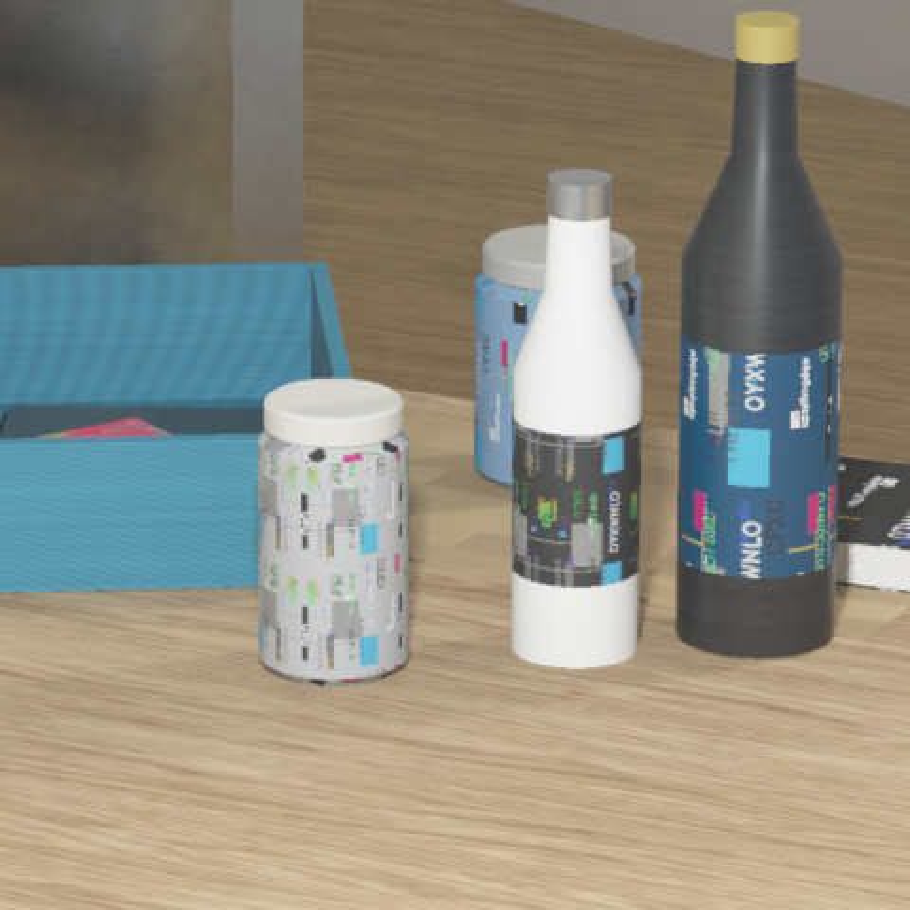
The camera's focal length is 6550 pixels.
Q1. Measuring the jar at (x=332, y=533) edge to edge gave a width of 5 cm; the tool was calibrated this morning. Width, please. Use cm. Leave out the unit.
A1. 5

